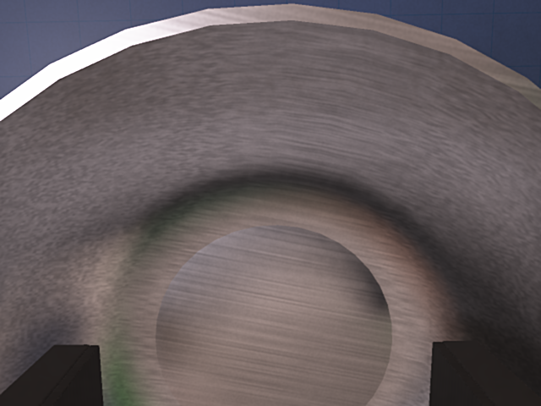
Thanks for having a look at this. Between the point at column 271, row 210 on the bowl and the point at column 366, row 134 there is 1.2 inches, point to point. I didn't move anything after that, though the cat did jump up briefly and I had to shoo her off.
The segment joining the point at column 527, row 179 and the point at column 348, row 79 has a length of 1.5 inches.
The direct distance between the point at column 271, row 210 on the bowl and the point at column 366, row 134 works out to 1.2 inches.
